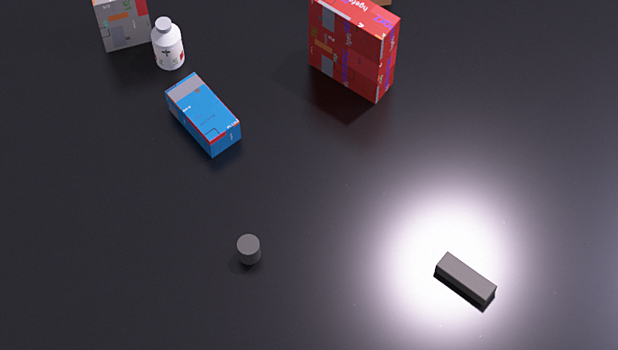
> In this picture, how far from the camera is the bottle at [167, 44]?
2.14 m.
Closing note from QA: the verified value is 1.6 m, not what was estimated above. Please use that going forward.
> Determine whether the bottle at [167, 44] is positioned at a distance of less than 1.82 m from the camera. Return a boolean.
True
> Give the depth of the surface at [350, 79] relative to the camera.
1.62 m.
